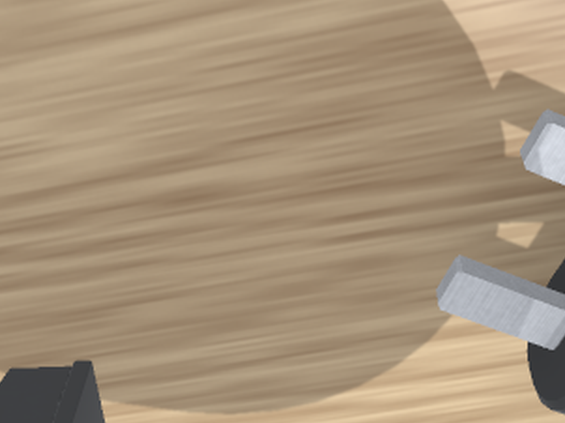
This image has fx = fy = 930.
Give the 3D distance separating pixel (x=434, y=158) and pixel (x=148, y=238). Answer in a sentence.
Between pixel (x=434, y=158) and pixel (x=148, y=238), the distance is 0.041 meters.
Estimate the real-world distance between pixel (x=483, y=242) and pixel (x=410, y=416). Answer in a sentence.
Taking depth into account, pixel (x=483, y=242) and pixel (x=410, y=416) are 0.034 meters apart.
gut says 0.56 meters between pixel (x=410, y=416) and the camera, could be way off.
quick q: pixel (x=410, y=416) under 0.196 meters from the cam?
yep
